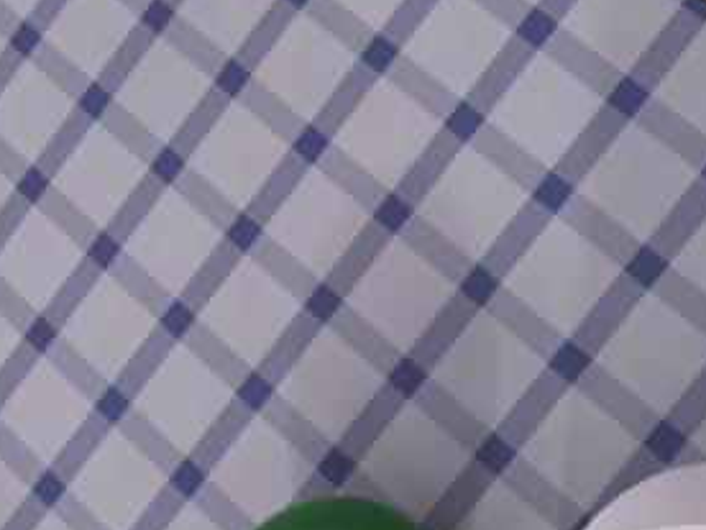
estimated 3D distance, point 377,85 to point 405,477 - 105 mm
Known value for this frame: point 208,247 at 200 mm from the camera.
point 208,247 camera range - 200 mm
